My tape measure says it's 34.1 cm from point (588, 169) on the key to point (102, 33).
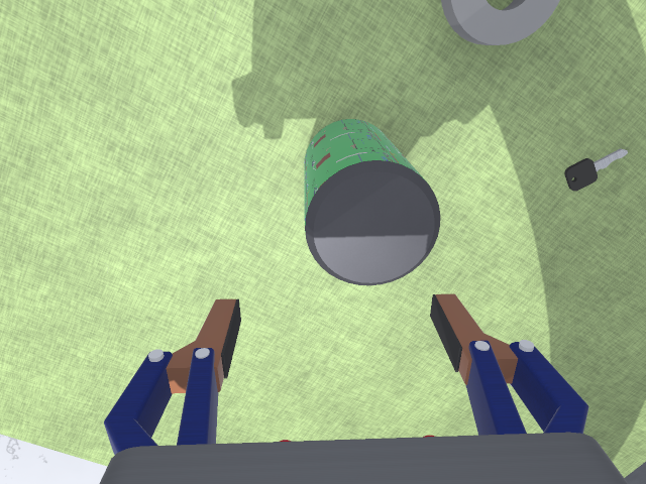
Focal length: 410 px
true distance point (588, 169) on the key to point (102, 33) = 34.1 cm
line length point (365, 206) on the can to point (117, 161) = 19.6 cm
